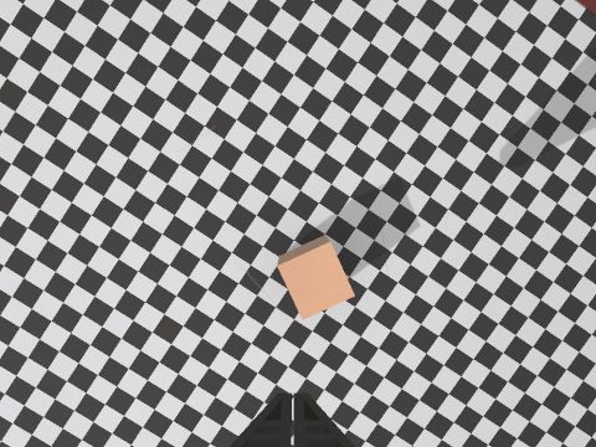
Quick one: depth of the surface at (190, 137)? 0.23 m
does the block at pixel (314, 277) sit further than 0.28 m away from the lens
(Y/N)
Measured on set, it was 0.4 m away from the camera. Y
